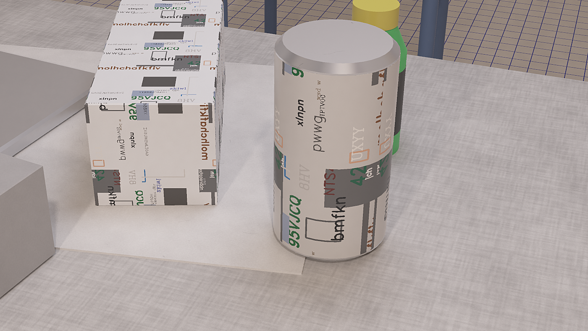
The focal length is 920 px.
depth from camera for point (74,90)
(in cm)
Depth: 67.3 centimetres.
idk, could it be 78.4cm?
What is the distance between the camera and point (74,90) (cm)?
It's roughly 67.3 centimetres from the lens.
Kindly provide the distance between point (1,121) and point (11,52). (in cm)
The distance is about 14.5 centimetres.
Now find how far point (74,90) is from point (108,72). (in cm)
approx 11.8 centimetres
